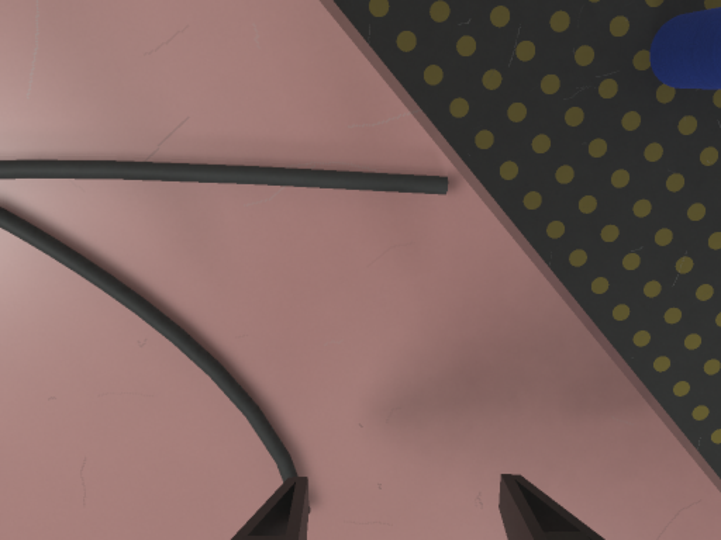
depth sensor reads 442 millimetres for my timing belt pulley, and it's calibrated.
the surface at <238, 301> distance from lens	130 millimetres.
